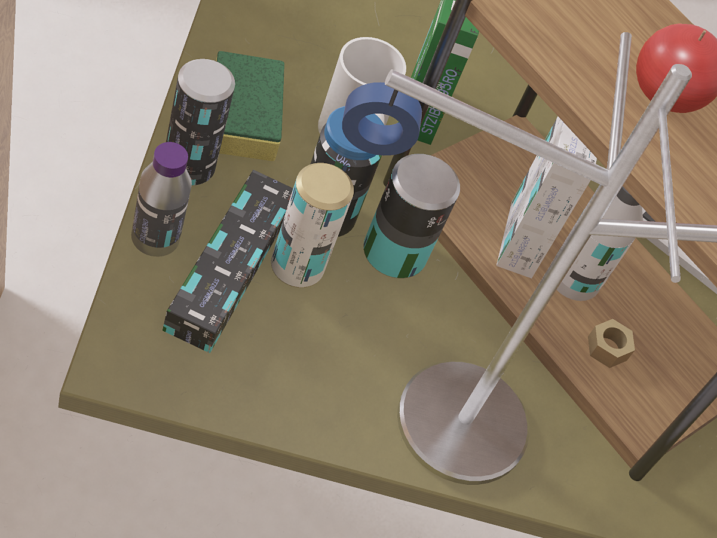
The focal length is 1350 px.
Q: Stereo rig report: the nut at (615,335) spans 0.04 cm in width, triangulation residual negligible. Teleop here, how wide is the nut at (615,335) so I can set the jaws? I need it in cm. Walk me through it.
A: 0.04 cm can't be right, so I'll go by the picture.
Distance from the camera ≈ 130.4 cm
Endpoints: (591, 331), (630, 355)
Apparent span = √((630 - 591)² + (355 - 331)²) = 46 px
True span = distance from the camera × apparent span / focal length = 130.4 × 46 / 1350 = 4.4 cm
